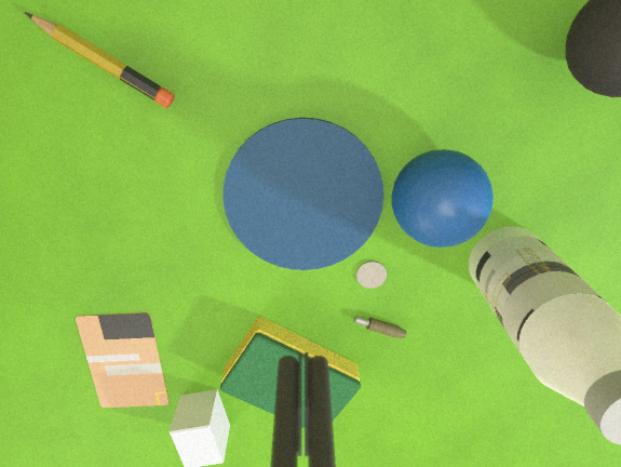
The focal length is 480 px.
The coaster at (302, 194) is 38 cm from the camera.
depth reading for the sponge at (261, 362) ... 41.5 cm
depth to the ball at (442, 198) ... 31.7 cm
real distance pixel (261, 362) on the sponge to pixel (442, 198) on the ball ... 21 cm
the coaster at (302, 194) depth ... 38 cm
